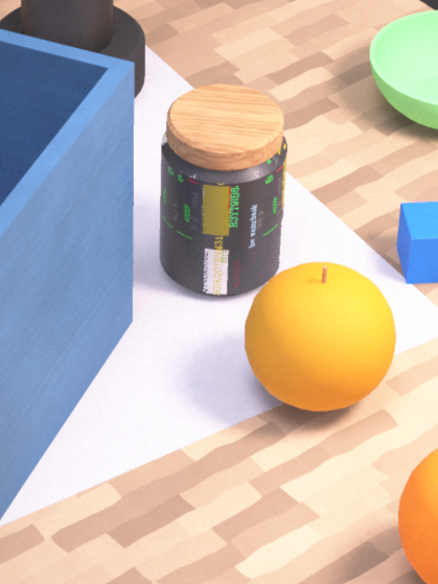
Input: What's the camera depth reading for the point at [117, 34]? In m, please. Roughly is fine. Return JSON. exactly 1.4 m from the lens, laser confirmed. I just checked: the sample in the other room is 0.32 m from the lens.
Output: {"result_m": 1.4}
